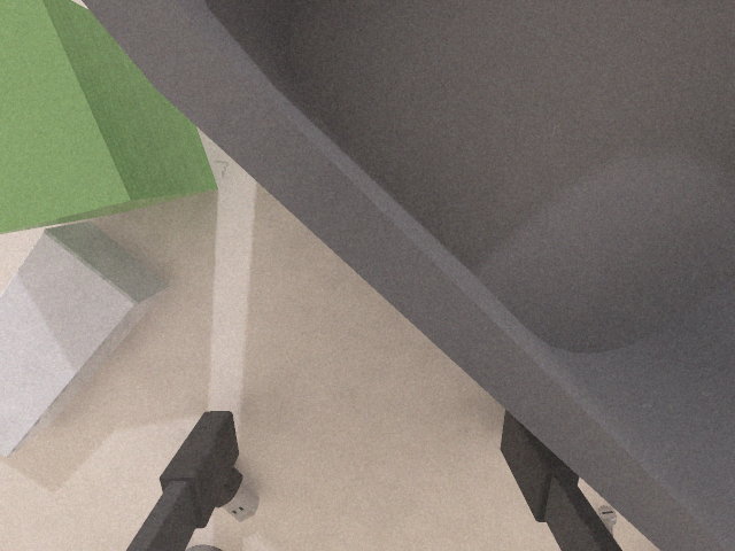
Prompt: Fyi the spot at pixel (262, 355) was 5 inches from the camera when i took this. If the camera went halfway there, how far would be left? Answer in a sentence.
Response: It works out to 2.5 inches.

